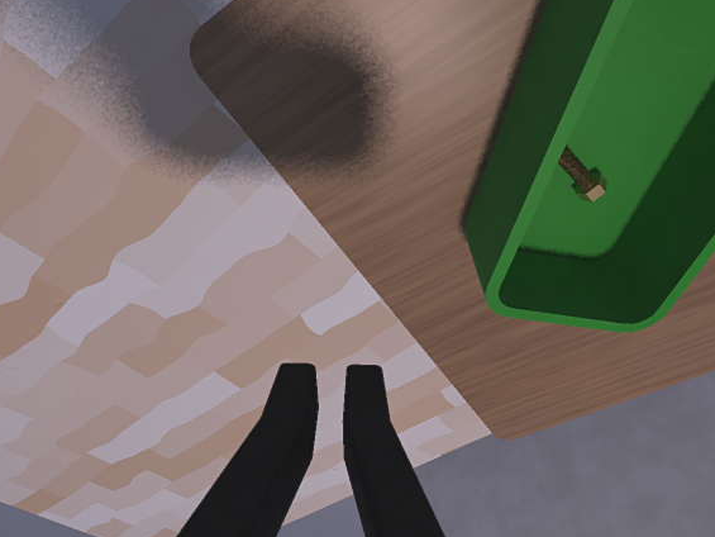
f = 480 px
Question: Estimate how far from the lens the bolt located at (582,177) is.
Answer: 0.23 m

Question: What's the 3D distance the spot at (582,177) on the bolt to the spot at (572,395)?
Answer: 0.19 m

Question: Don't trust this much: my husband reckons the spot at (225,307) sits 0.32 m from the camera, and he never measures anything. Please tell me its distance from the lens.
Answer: 0.3 m

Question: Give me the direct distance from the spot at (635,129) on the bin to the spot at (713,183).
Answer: 0.04 m

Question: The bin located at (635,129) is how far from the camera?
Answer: 0.22 m

